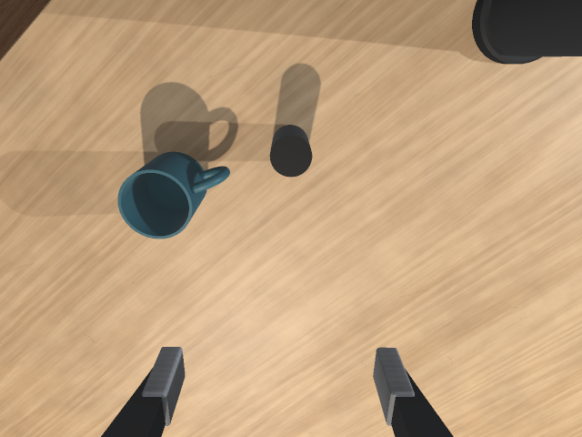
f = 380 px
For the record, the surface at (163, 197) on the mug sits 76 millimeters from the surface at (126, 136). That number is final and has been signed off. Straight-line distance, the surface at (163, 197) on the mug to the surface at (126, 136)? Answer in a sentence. That's given as 76 millimeters.
